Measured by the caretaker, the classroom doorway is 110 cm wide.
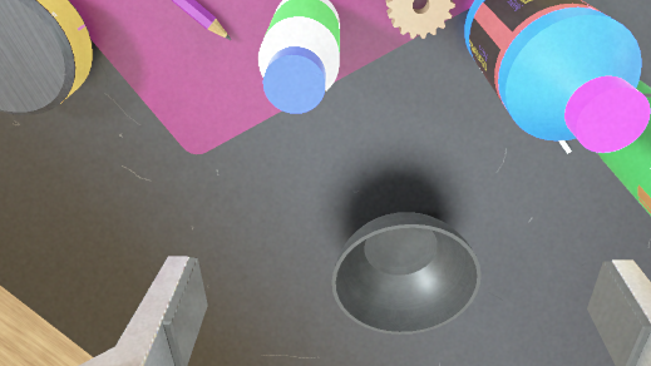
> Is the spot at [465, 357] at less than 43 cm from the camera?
no
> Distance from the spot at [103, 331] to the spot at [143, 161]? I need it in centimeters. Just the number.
20.3
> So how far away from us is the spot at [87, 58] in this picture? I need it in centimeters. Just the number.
33.6
